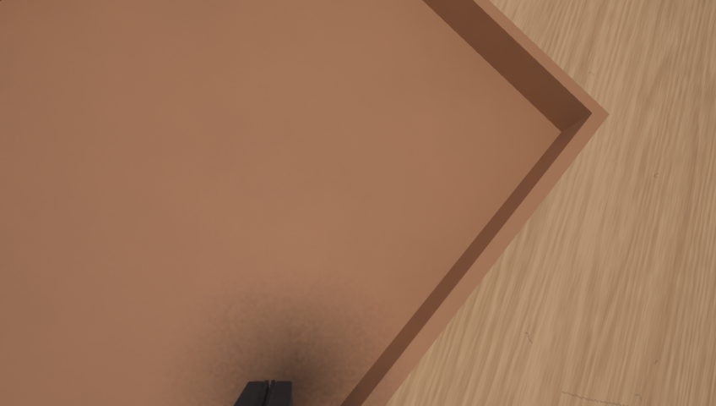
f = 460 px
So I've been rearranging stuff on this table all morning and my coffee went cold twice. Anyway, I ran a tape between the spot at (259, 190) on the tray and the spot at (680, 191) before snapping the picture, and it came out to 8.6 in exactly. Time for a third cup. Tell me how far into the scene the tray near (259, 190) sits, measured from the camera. 7.5 in
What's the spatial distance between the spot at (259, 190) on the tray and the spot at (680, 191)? 8.6 in
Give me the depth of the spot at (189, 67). 7.8 in
